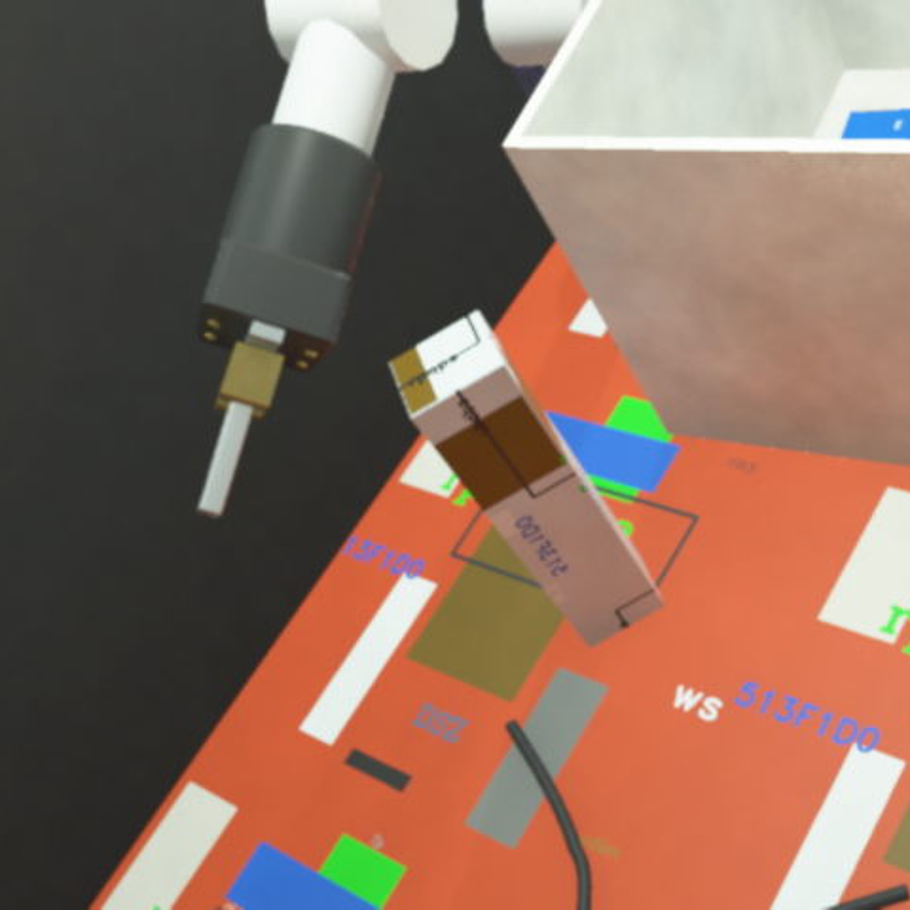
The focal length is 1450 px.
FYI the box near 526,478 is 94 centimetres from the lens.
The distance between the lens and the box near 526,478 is 94 centimetres.
